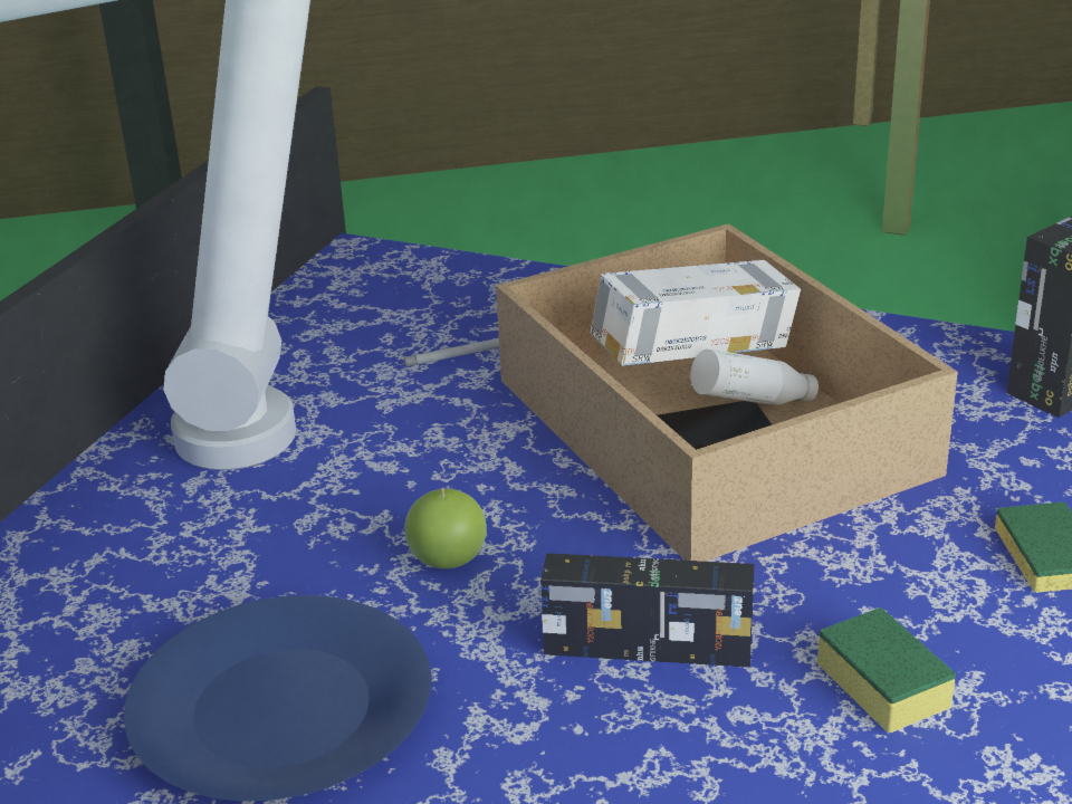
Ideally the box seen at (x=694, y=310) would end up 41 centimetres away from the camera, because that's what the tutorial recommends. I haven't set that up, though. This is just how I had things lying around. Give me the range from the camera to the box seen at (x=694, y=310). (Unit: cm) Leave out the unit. 163
